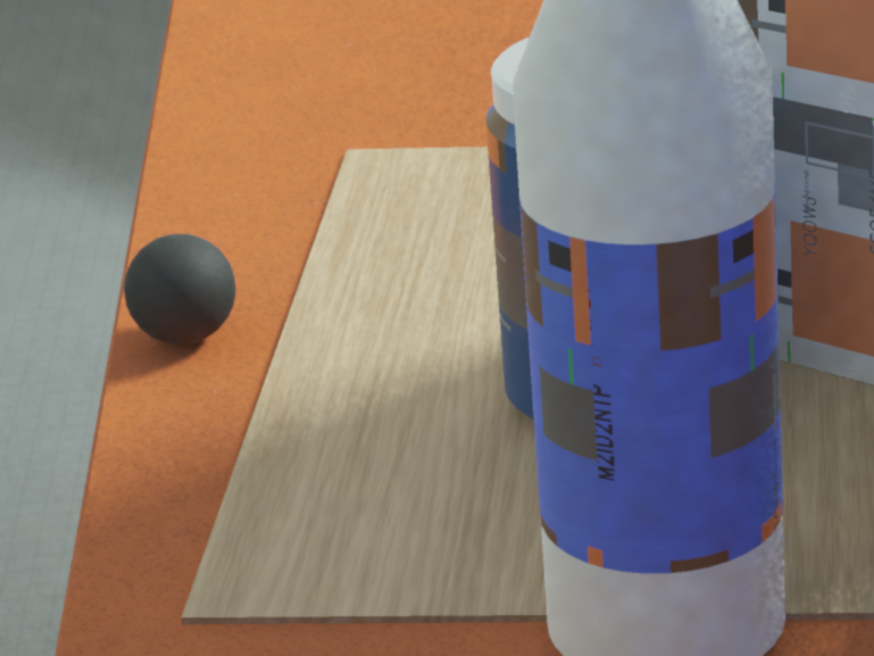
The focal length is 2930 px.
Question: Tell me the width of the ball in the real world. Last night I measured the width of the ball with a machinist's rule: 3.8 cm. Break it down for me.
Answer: Actual size = 3.8 cm (as stated)
No estimate is needed, so the answer is 3.8 cm.
